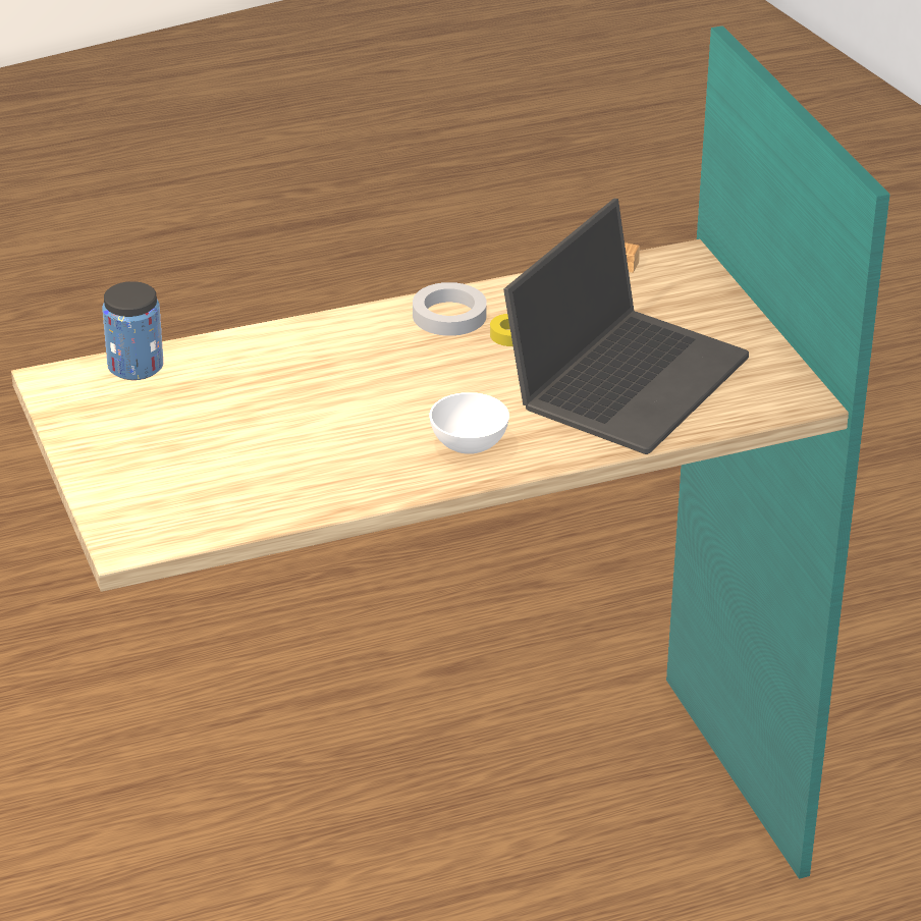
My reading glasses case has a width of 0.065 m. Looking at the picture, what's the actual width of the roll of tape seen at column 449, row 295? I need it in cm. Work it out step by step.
Depth ≈ 398.9 cm
Edge pixels: (413, 309), (486, 309)
Apparent size = 486 - 413 = 73 px
Focal length ≈ 2670 px
True size = depth × apparent size / focal length = 398.9 × 73 / 2670 = 10.9 cm
